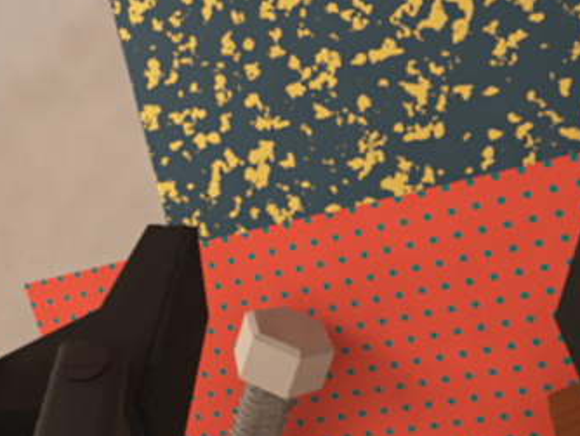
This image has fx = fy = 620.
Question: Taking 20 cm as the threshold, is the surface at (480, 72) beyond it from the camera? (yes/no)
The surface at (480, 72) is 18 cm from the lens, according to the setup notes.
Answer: no

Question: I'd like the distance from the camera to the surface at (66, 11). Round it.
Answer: about 81 cm

